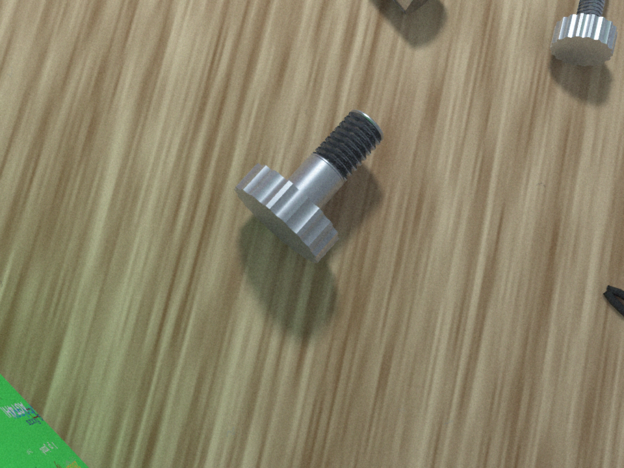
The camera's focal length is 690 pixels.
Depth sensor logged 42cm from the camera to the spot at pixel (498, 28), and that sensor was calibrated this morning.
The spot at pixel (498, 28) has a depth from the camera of 42cm.
